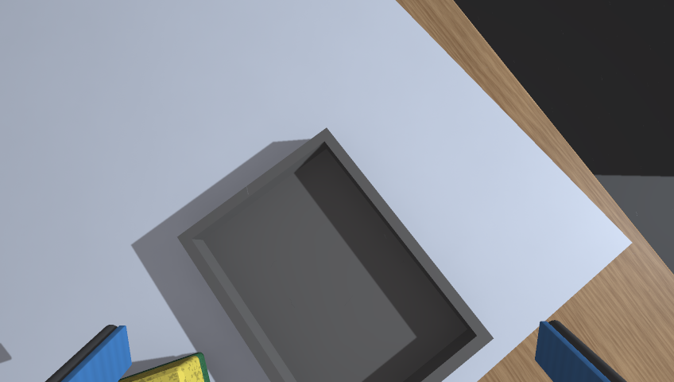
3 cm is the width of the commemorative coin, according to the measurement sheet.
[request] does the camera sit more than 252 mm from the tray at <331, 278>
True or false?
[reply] false
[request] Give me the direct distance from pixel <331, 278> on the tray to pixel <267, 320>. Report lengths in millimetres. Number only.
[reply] 47
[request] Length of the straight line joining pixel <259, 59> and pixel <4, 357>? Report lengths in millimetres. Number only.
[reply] 258
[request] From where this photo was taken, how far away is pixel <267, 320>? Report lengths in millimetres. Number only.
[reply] 208
